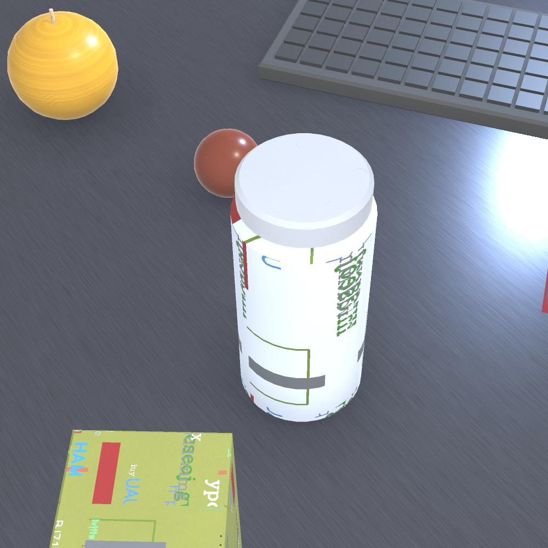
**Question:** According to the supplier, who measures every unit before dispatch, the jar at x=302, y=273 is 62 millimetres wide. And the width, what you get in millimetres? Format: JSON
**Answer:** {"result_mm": 62}

